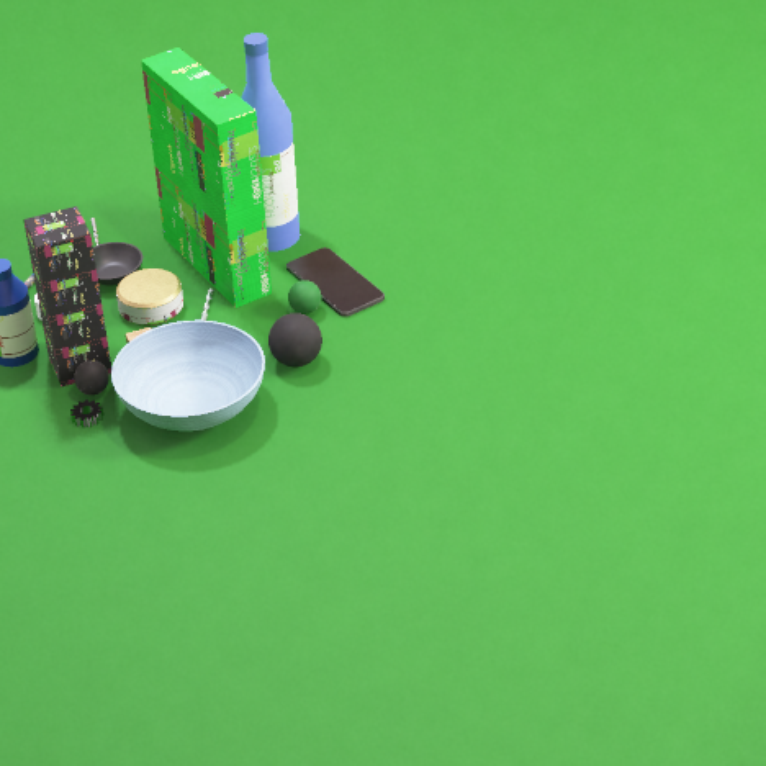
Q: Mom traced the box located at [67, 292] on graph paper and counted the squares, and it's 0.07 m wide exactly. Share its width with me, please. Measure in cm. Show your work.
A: Physical span ≈ 7.0 cm, as given
Answer: 7.0 cm
